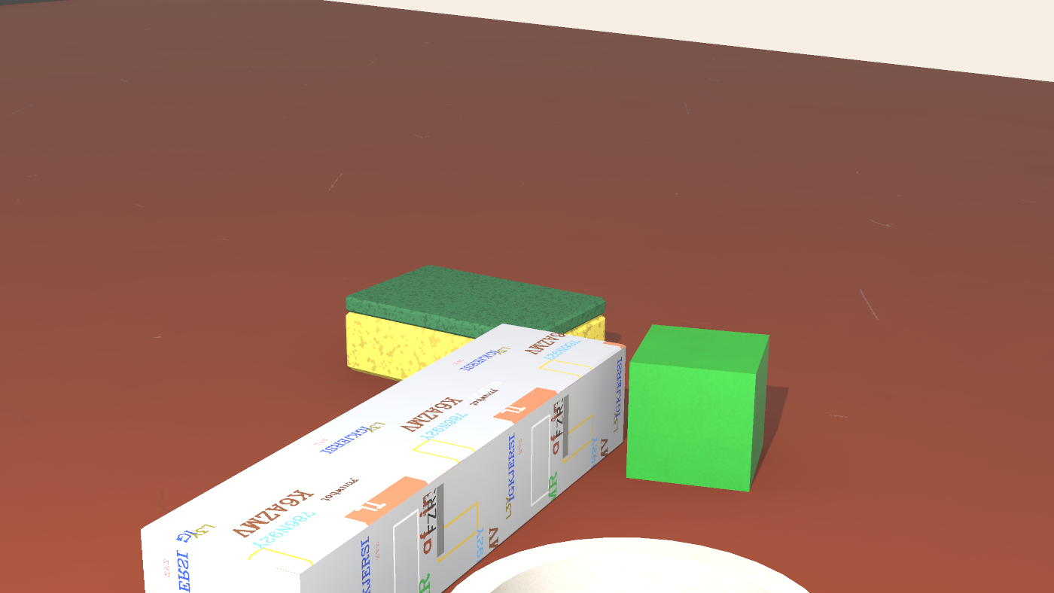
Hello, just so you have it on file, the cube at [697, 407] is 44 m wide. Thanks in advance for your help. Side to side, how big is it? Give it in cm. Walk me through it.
44 m can't be right, so I'll go by the picture.
Distance ≈ 47.3 cm
Edge pixels: (629, 401), (764, 413)
Apparent span = √((764 − 629)² + (413 − 401)²) = 136 px
Focal length ≈ 1470 px
Physical span = distance × apparent span / focal length = 47.3 × 136 / 1470 = 4.4 cm
